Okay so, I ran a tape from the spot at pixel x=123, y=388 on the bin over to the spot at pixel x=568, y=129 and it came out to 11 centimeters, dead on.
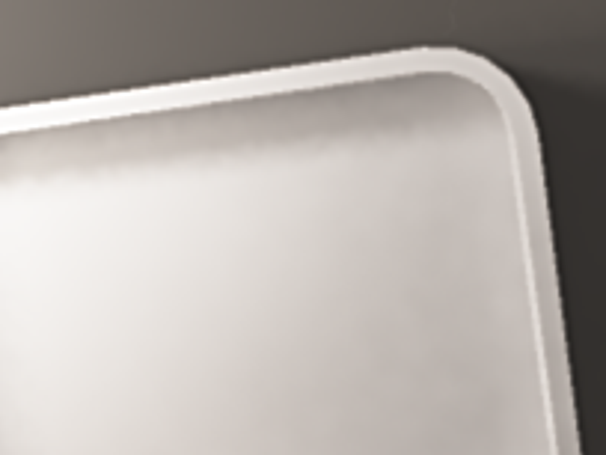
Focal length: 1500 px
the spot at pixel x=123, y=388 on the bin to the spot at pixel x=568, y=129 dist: 11 centimeters
